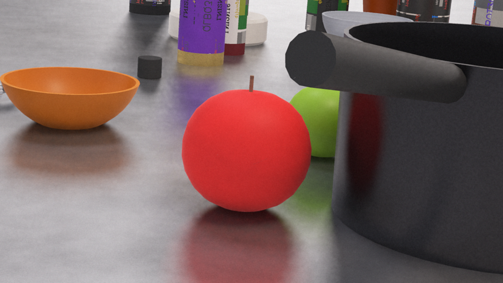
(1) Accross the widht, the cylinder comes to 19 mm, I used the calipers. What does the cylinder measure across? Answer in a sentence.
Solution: Edge to edge, the cylinder spans 19 mm.
